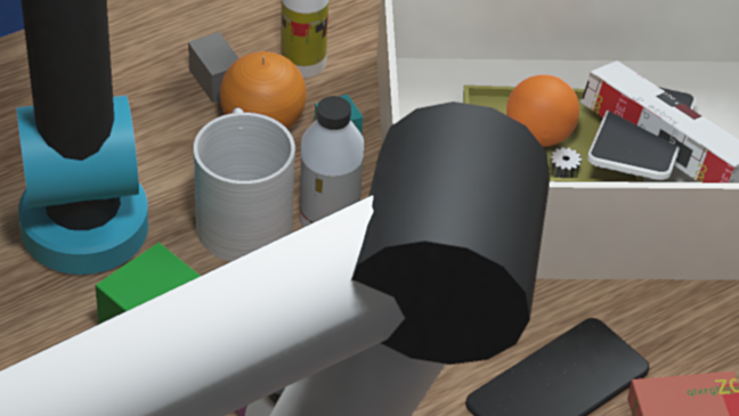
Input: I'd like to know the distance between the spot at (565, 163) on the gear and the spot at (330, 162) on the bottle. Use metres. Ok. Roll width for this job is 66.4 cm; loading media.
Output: 0.25 m
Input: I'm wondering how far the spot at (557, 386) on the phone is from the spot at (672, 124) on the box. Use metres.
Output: 0.3 m
